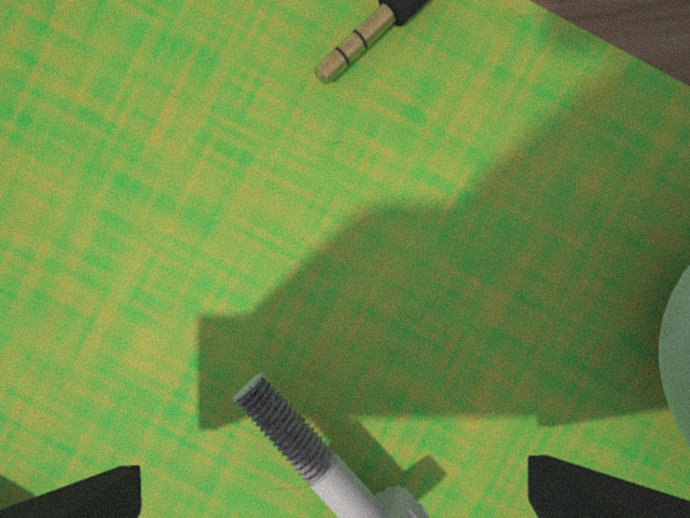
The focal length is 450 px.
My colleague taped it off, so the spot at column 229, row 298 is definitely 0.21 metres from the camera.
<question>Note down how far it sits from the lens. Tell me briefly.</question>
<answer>0.21 metres from the camera.</answer>
